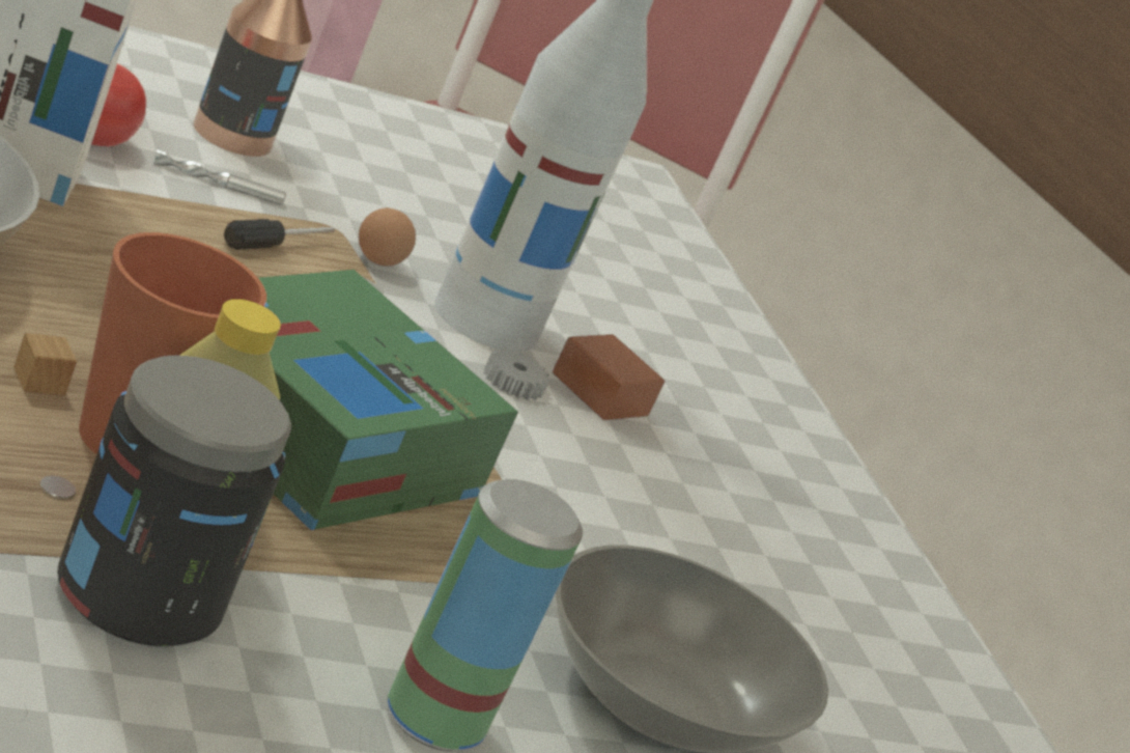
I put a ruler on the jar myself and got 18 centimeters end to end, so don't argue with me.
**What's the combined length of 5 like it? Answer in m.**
0.9m

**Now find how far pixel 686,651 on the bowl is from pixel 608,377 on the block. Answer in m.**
0.346m

